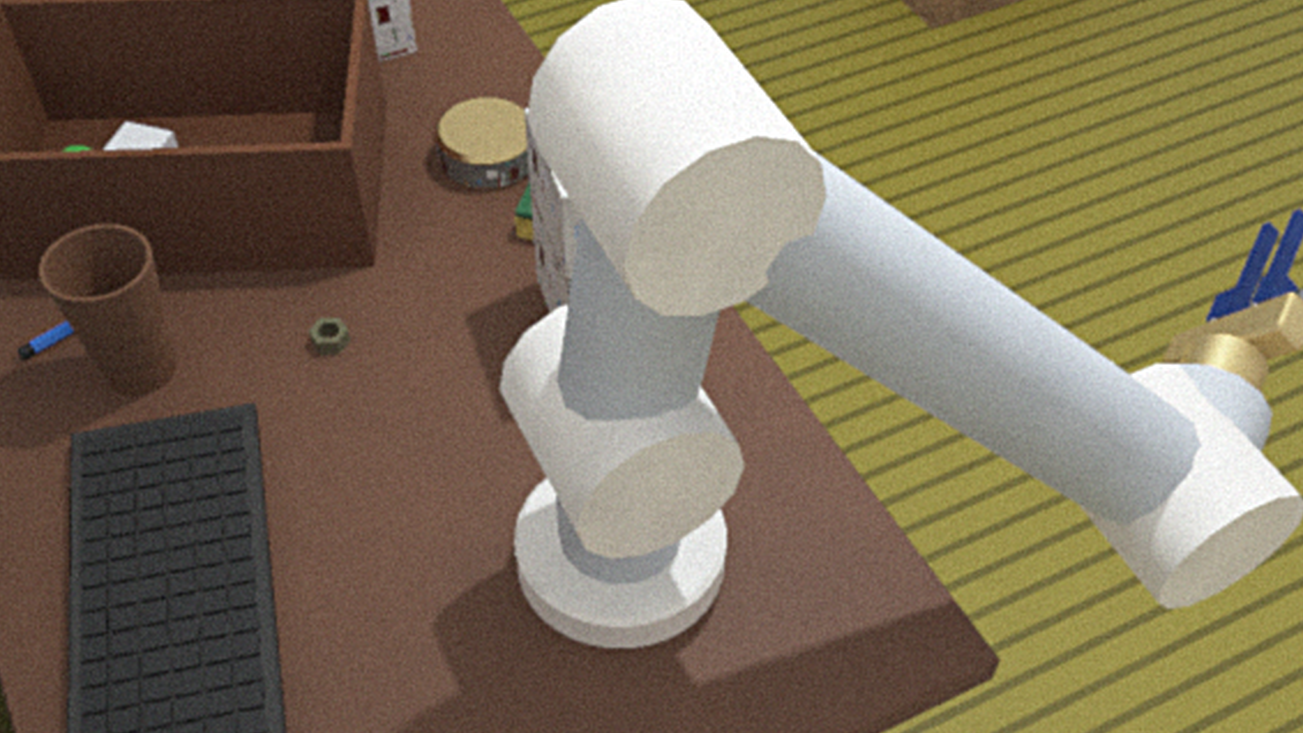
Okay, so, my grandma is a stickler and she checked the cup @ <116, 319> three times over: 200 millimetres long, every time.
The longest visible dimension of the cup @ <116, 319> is 200 millimetres.
